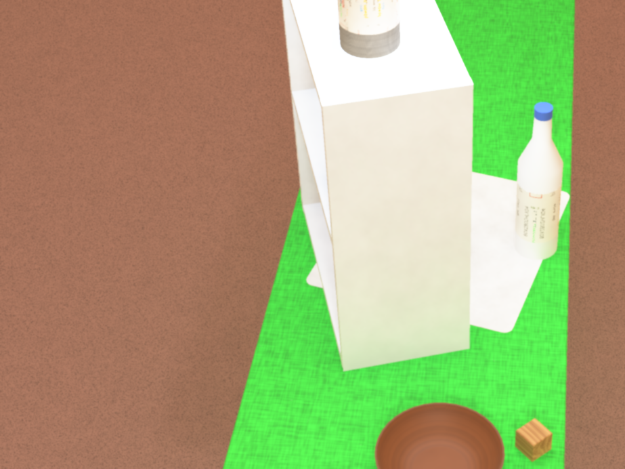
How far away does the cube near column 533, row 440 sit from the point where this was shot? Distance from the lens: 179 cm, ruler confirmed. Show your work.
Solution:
Depth ≈ 179.0 cm (as stated)
There's nothing to calculate: the depth is 179.0 cm.
